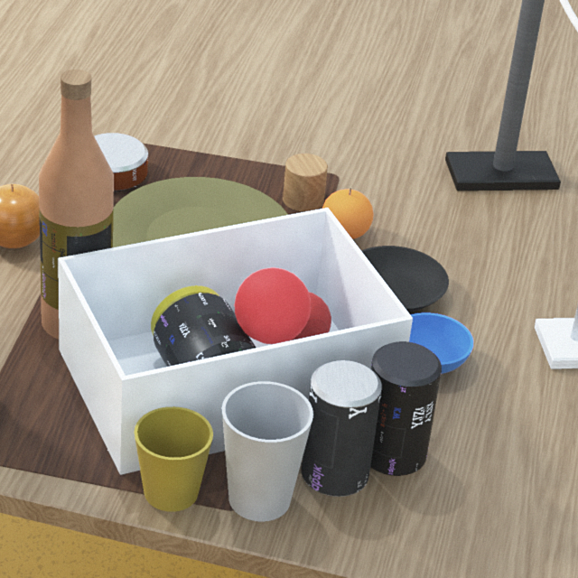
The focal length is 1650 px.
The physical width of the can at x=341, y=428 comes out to 0.06 m.
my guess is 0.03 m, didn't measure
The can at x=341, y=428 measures 0.06 m across.
